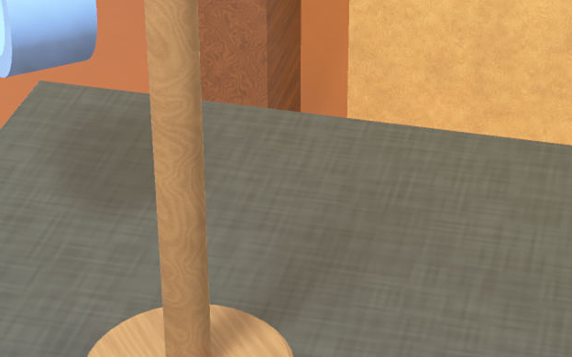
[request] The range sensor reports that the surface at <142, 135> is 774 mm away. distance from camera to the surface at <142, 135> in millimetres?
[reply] 774 mm
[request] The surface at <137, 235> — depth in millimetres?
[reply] 698 mm
